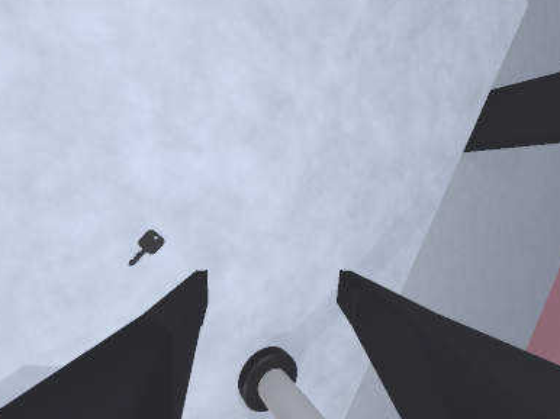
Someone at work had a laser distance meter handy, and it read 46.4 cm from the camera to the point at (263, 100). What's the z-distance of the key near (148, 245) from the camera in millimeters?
370 mm.
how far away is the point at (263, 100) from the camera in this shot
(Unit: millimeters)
464 mm.
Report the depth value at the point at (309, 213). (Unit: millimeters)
538 mm.
